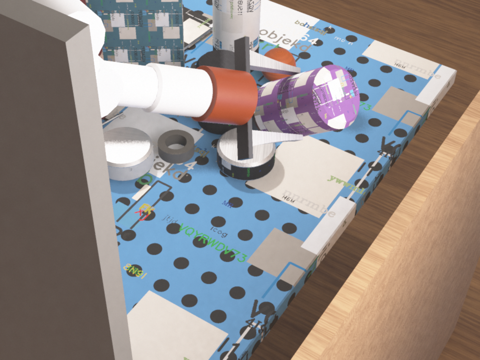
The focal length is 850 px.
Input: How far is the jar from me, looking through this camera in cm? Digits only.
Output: 89.9
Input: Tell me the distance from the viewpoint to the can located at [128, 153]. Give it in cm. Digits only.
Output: 120.8
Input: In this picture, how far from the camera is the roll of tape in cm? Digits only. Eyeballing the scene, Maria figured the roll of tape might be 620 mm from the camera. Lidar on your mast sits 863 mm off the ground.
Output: 123.3
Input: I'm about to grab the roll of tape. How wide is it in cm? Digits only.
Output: 5.3
